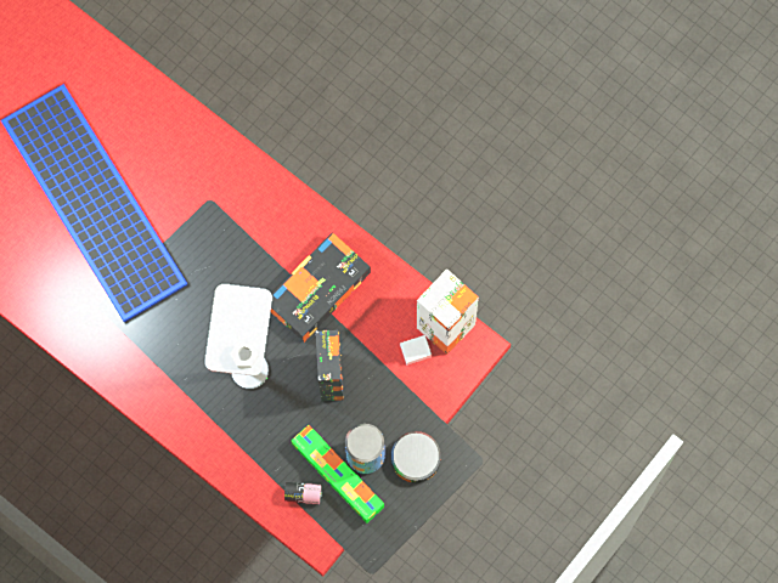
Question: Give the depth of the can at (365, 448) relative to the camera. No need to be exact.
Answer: Somewhere near 4.2 m.

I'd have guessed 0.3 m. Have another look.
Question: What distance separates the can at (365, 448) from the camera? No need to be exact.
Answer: It's roughly 4.2 m from the lens.

